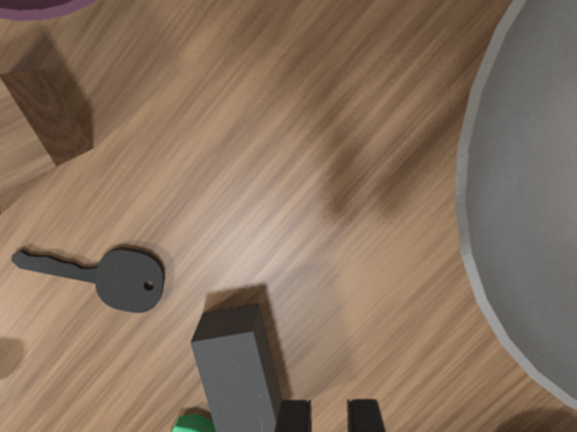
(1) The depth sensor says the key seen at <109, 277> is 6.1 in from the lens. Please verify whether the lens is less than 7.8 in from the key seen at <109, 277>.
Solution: Yes
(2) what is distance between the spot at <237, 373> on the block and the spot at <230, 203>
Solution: 1.8 in
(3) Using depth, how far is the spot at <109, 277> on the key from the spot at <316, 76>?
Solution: 3.1 in
